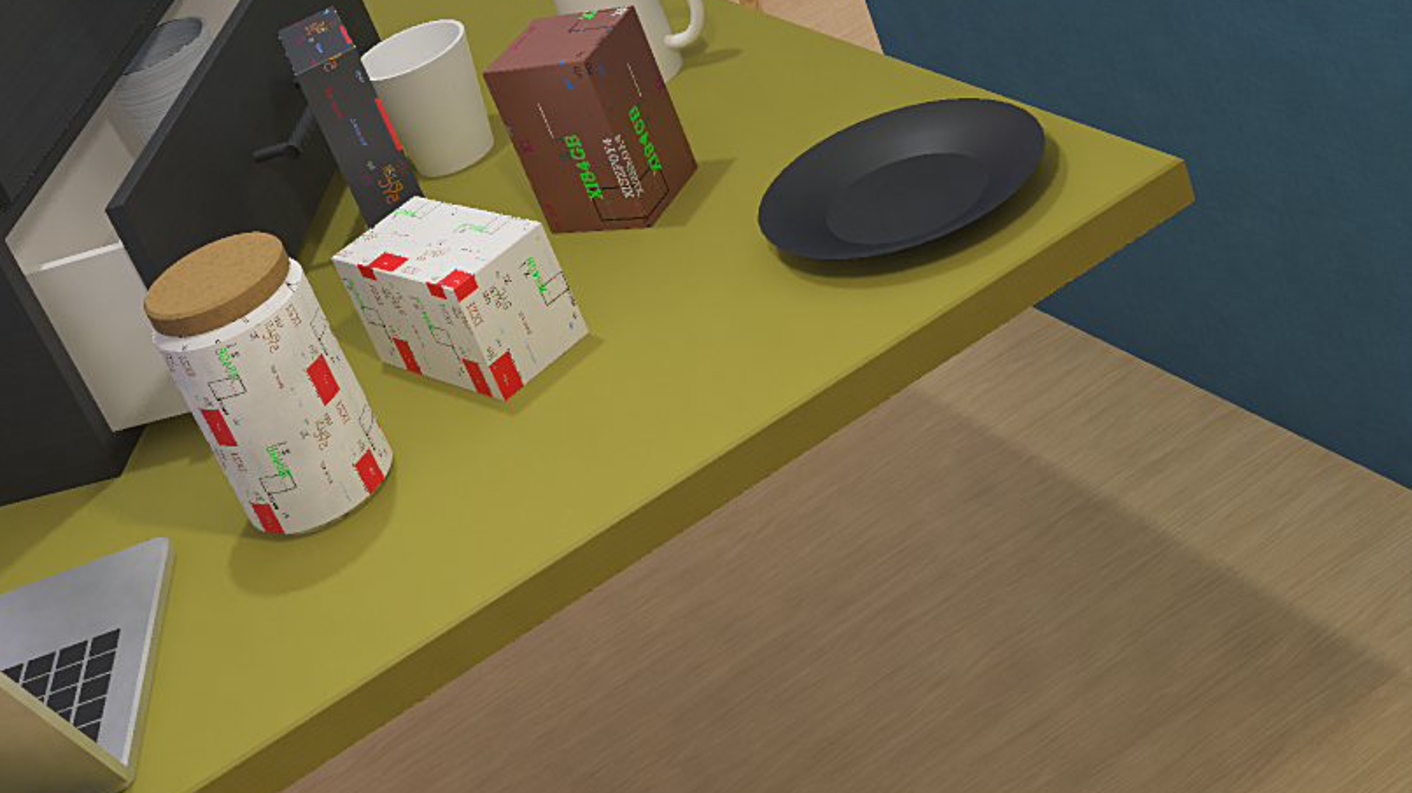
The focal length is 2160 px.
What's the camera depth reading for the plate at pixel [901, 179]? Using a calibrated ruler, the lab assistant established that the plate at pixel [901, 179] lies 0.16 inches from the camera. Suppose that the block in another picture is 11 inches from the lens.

About 49.9 inches, going by the photo. Is 0.16 inches a typo?

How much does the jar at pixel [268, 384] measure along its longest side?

6.5 inches end to end.

